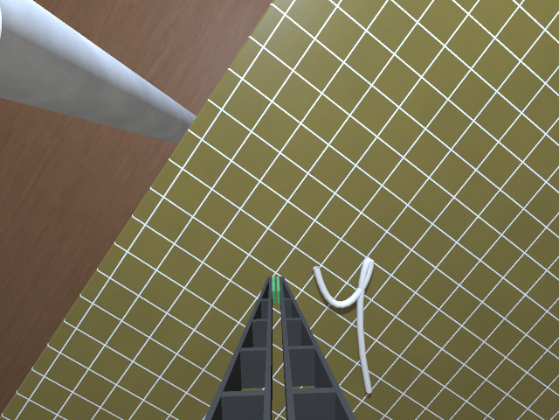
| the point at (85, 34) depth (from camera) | 0.893 metres |
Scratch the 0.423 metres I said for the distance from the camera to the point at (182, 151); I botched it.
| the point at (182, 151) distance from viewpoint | 0.22 metres |
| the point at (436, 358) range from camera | 0.257 metres |
